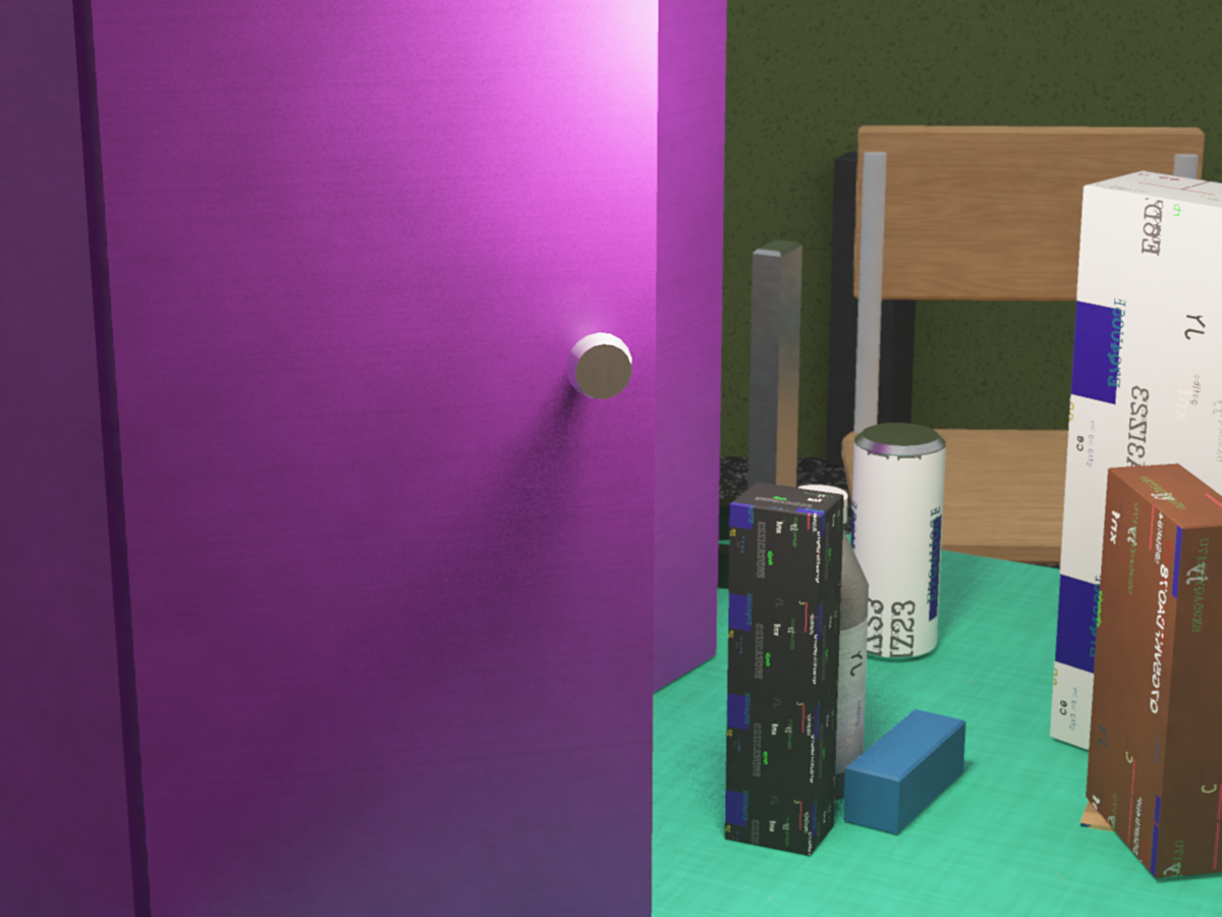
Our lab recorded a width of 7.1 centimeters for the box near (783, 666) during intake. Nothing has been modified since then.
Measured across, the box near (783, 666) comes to 7.1 centimeters.
